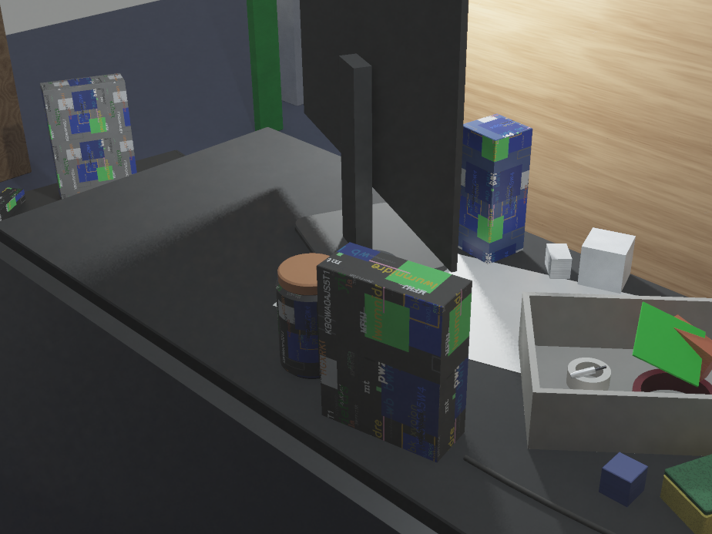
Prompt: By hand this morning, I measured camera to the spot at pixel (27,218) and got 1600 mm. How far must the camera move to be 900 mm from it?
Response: 700 mm.

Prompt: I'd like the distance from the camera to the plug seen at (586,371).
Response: 1170 mm.

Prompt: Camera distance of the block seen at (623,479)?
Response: 1009 mm.

